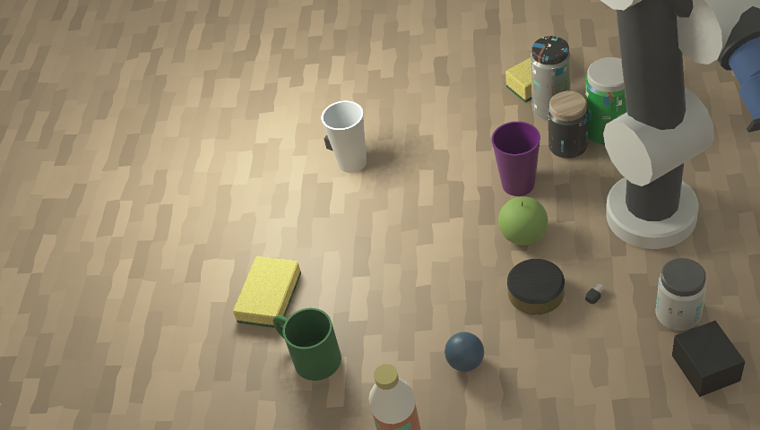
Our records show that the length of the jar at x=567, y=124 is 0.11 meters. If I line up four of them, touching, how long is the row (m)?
0.44 meters

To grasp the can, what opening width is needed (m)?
0.08 meters

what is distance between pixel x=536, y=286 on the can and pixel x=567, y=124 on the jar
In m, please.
0.3 meters

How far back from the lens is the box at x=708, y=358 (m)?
1.37 meters

